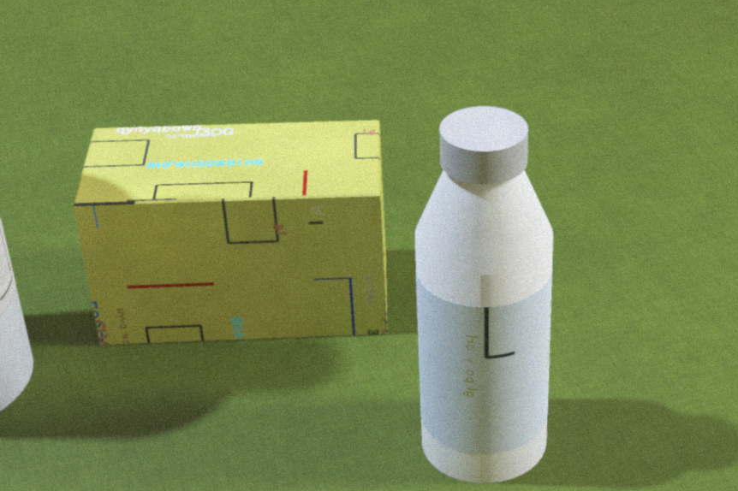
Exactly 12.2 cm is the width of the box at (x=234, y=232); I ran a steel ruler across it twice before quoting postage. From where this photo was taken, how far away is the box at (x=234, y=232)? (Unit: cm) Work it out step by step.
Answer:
Actual span = 12.2 cm (from the question)
Endpoints: (79, 237), (384, 225)
Span in pixels = sqrt((384 - 79)**2 + (237 - 225)**2) = 305 px
Focal length ~ 1530 px
Depth = focal length * actual span / span in pixels = 1530 * 12.2 / 305 = 61.2 cm
